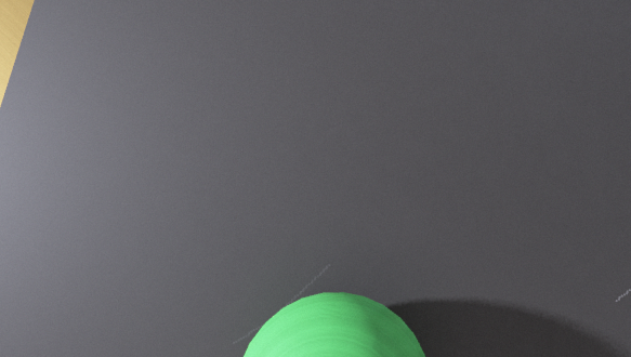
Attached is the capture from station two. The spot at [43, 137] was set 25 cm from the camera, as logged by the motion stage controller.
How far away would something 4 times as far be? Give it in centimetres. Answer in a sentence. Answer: That comes to 100 cm.
